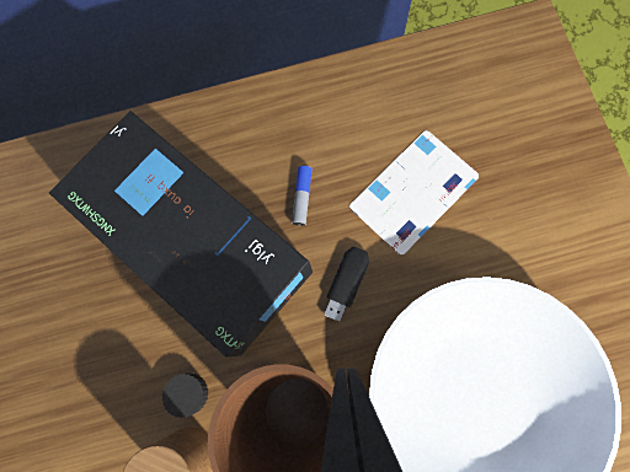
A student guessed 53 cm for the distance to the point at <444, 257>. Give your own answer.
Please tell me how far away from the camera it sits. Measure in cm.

34.8 cm

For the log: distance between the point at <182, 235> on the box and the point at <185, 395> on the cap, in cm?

10.8 cm

